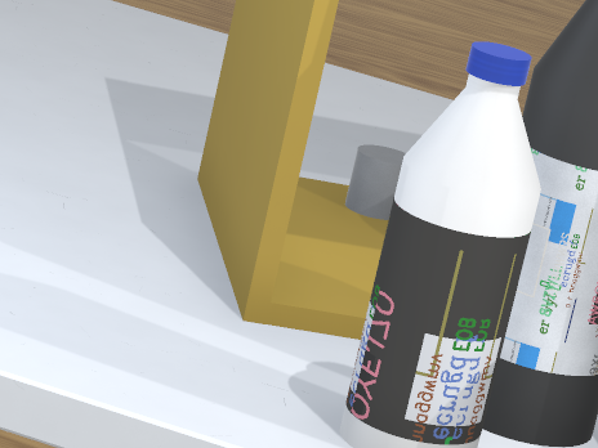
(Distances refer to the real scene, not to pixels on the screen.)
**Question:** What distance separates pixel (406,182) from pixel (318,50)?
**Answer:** 0.17 m

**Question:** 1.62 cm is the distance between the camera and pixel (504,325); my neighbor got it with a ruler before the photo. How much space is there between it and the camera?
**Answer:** 1.62 cm can't be right. It looks like about 1.62 m.

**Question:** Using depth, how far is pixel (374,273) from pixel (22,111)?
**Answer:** 0.33 m

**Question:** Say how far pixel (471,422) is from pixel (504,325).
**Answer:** 0.05 m

